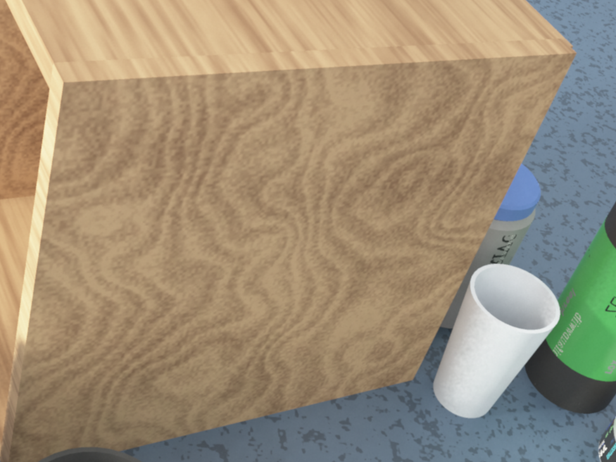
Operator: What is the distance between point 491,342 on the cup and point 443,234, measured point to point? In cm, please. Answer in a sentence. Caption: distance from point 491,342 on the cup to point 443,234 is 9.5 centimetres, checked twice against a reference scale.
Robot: The distance from point 491,342 on the cup to point 443,234 is 9.5 centimetres.
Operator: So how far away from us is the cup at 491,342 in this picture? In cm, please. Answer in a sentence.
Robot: The camera sees the cup at 491,342 at a depth of 73.6 centimetres.
